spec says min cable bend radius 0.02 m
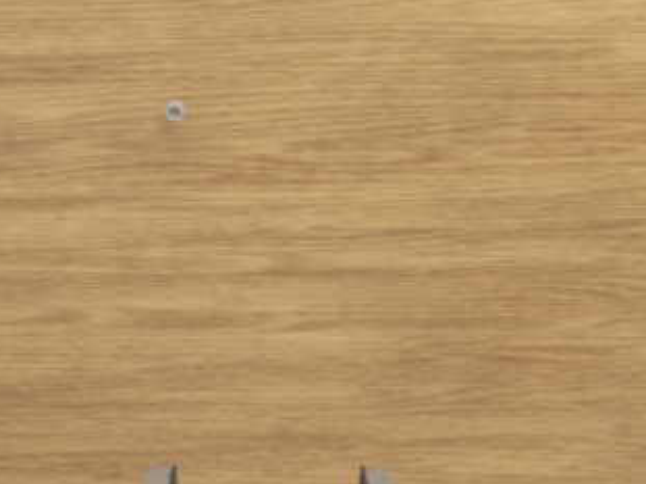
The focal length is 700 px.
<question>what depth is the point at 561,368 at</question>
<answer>0.467 m</answer>
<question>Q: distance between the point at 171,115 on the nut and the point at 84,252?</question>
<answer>0.104 m</answer>
